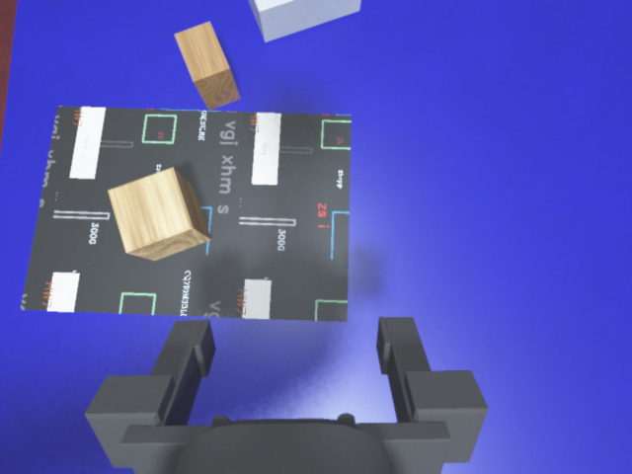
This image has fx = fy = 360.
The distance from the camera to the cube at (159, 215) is 207 mm.
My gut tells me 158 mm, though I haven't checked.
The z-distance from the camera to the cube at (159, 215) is 207 mm.
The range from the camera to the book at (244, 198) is 250 mm.
